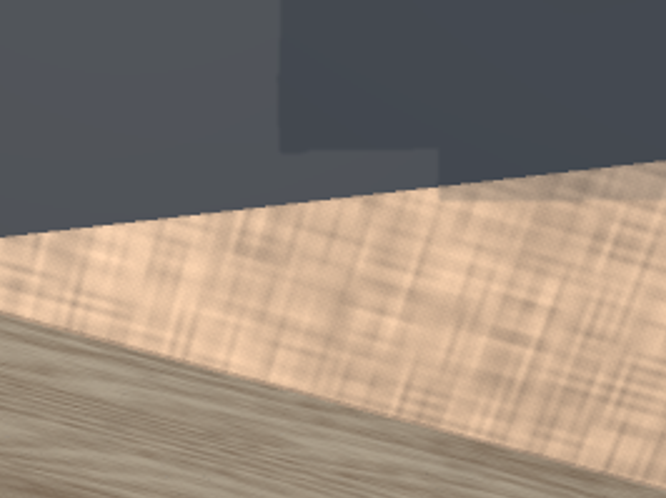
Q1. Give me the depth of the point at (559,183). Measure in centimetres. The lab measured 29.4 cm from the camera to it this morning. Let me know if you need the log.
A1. 29.4 cm

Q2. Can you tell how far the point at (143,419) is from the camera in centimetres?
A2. 134 cm

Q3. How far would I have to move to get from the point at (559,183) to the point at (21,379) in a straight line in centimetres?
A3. 110.3 cm

